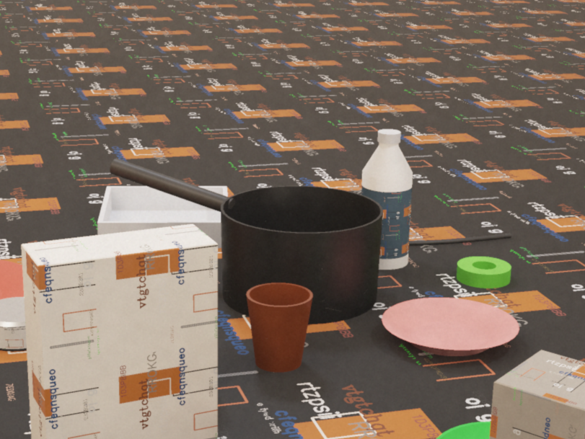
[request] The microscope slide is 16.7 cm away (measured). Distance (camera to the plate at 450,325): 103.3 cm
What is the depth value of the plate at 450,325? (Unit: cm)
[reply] 103.3 cm
